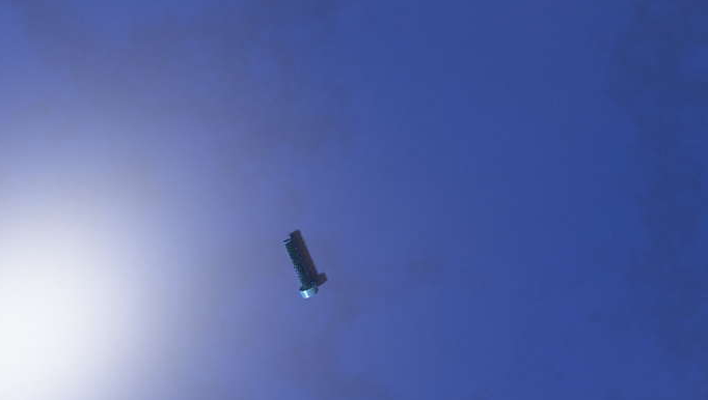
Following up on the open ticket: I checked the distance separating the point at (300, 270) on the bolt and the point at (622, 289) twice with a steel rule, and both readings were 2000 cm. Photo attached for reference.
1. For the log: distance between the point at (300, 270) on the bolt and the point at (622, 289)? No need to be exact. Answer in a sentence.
I think there's been a mix-up: it looks like 10 cm, not 2000 cm.
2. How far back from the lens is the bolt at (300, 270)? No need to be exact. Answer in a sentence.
That's 21 cm.
